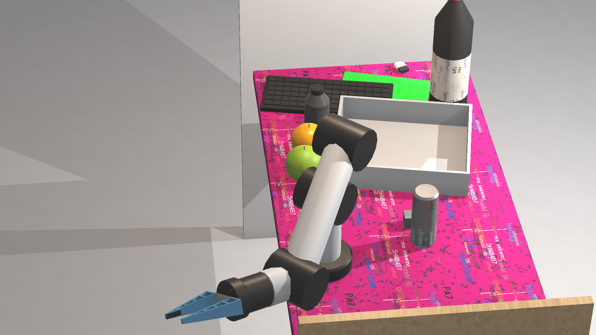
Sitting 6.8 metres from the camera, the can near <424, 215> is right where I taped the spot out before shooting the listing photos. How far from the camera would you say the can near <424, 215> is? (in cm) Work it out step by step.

Distance from the camera ≈ 680.0 cm (given)
No estimate is needed, so the answer is 680.0 cm.
